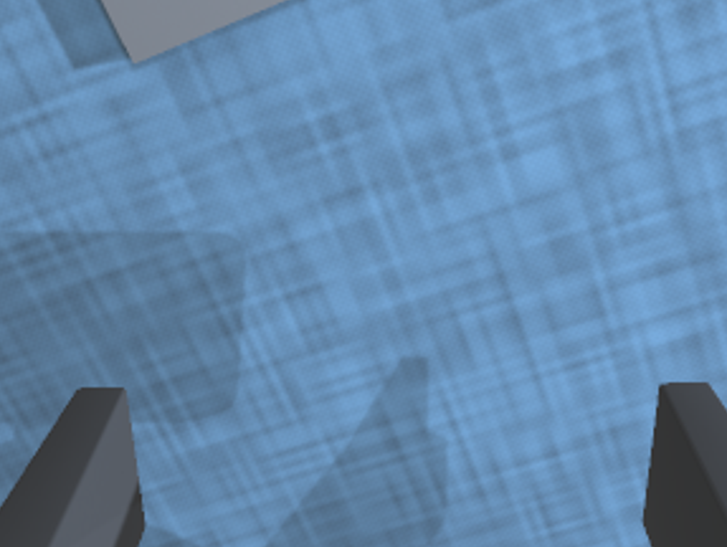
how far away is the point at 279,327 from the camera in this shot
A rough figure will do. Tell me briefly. Looks like 0.24 meters.
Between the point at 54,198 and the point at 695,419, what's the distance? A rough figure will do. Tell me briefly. ~0.16 meters
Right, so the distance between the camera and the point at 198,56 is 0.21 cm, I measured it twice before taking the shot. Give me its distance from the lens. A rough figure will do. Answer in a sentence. I think there's been a mix-up: it looks like 0.21 meters, not 0.21 cm.
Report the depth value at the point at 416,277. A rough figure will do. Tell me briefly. 0.23 meters or so.
